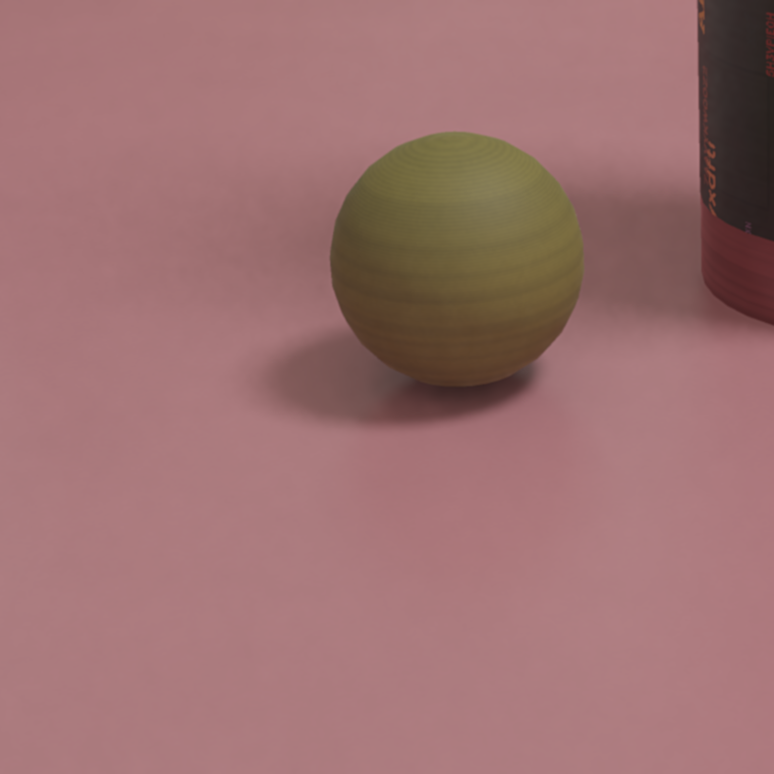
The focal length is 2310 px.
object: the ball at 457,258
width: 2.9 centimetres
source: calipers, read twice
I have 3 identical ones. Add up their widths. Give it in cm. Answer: 8.7 centimetres
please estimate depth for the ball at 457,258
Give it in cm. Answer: Roughly 25.6 centimetres
